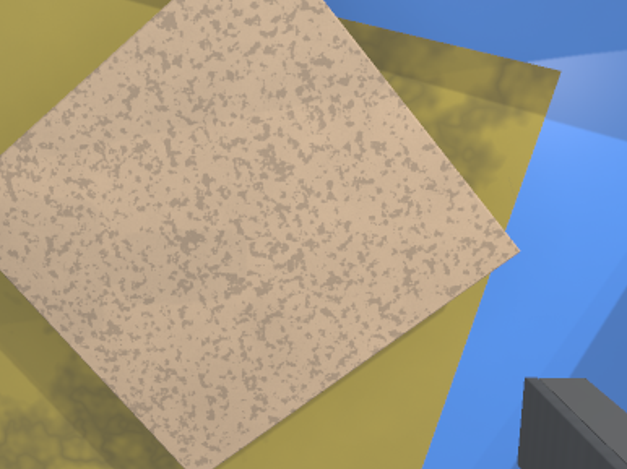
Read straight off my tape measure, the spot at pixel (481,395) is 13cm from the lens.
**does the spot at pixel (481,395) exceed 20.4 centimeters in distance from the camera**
no

